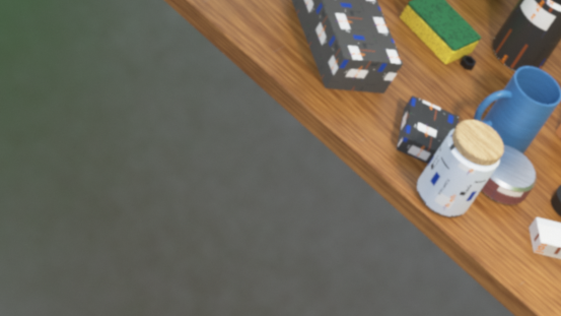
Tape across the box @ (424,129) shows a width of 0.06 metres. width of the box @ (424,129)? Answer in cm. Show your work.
Real size ≈ 6.0 cm (given)
So the width is 6.0 cm.
